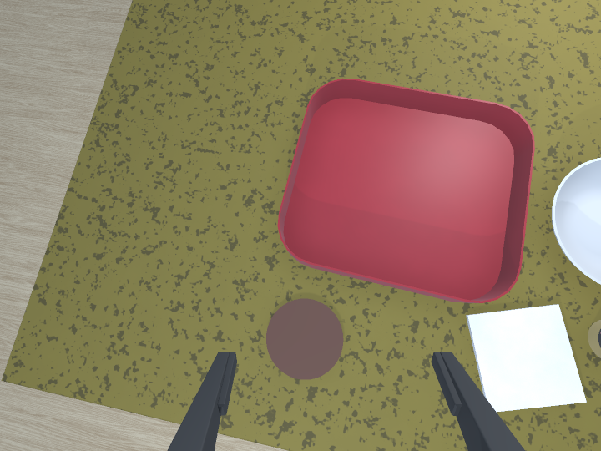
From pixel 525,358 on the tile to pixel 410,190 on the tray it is 229 millimeters.
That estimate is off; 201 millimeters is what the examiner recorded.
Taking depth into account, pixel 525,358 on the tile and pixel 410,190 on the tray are 201 millimeters apart.
